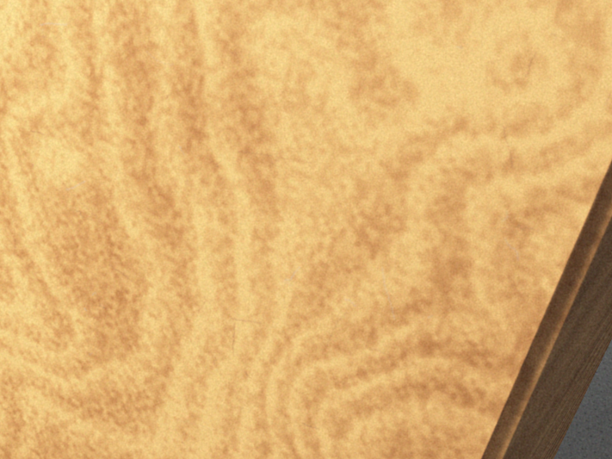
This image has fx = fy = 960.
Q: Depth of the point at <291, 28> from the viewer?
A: Around 186 millimeters.
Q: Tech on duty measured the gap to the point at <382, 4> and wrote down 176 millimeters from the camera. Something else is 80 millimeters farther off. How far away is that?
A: 256 millimeters.
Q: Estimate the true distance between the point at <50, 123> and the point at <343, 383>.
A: Around 91 millimeters.
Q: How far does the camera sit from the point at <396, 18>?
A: Around 175 millimeters.
